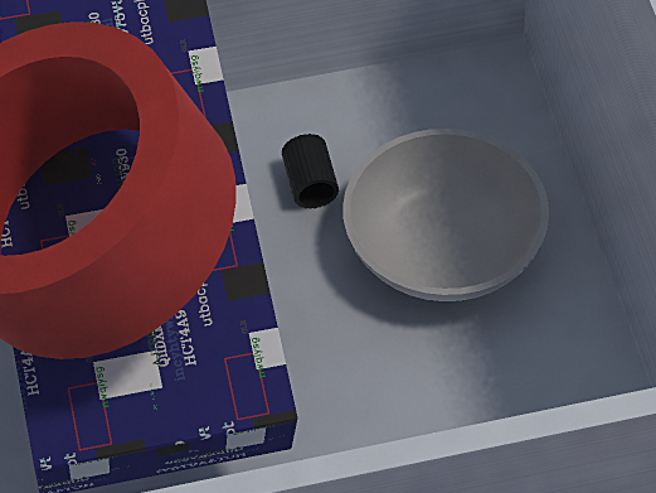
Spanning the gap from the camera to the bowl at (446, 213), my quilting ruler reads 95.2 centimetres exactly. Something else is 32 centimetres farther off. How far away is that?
127.2 centimetres

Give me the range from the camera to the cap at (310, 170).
around 94.7 centimetres

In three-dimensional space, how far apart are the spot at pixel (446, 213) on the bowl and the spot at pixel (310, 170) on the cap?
around 5.9 centimetres

